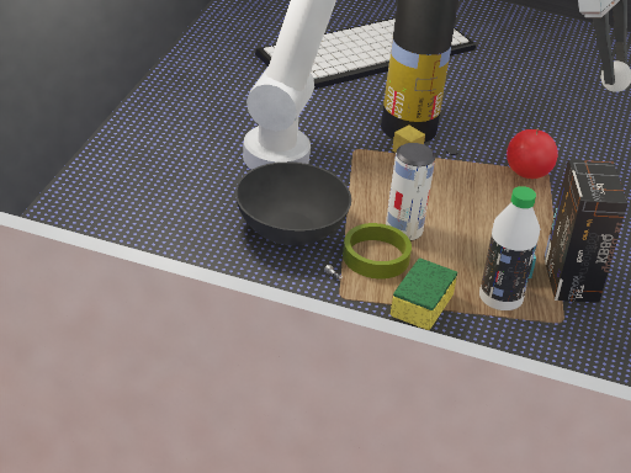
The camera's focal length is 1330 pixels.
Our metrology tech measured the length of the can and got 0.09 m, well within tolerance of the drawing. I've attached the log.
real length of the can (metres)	0.09
